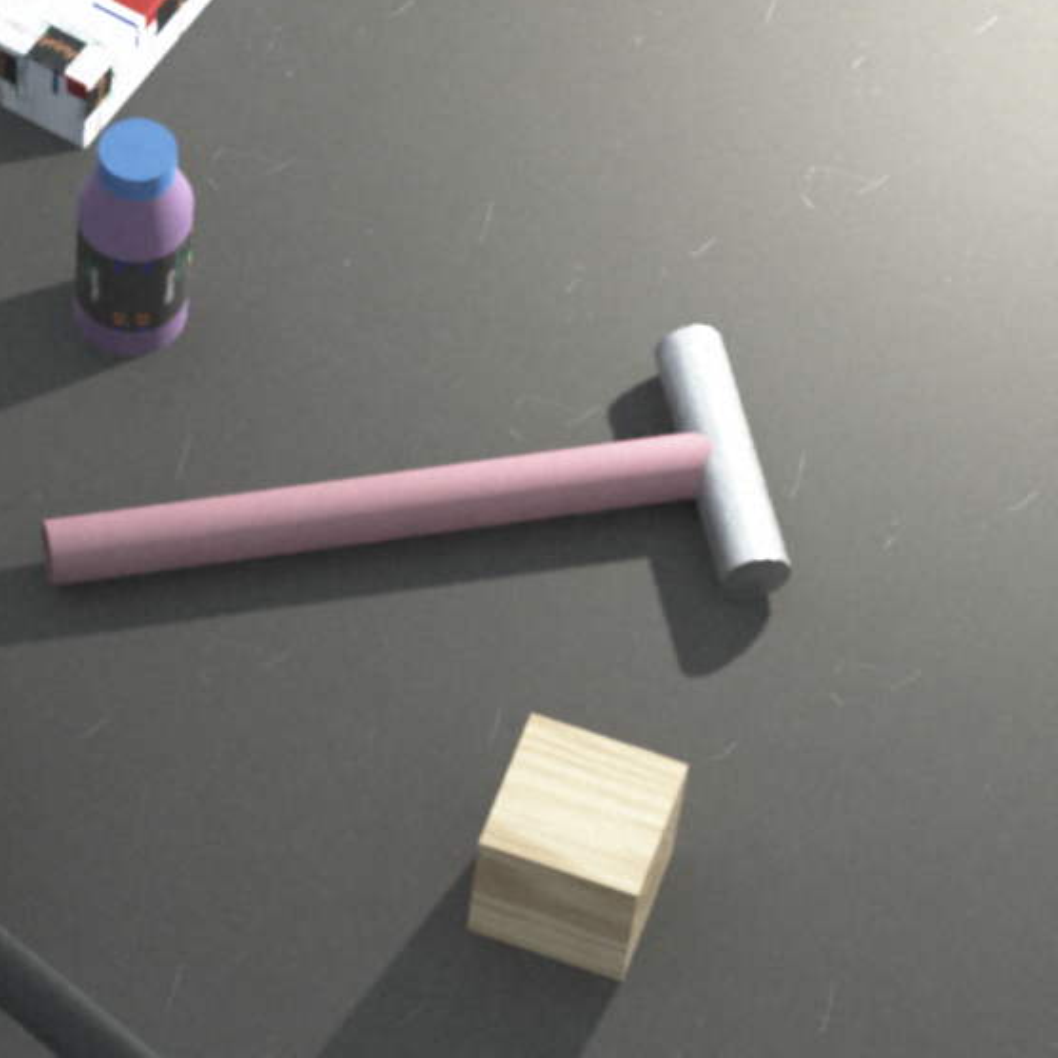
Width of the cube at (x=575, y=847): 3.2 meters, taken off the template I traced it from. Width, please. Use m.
It looks closer to 0.06 meters, so I'd double-check that 3.2 meters.
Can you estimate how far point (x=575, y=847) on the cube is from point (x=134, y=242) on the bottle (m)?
0.3 meters
